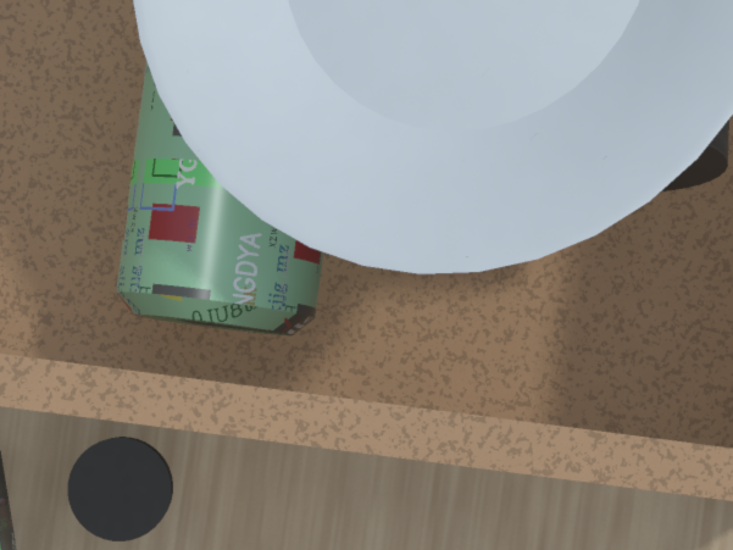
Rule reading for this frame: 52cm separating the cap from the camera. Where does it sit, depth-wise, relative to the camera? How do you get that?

Distance from the camera ≈ 52.0 cm (your figure)
Answer: 52.0 cm
